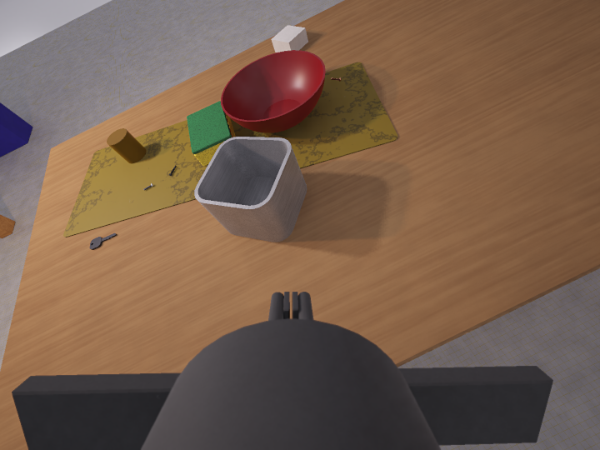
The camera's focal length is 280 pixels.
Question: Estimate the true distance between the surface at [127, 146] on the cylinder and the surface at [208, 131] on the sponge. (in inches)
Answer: 6.5

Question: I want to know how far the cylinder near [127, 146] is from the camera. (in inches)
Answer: 19.6

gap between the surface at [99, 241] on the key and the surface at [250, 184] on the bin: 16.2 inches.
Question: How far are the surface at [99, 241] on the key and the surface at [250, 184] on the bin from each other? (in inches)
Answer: 16.2

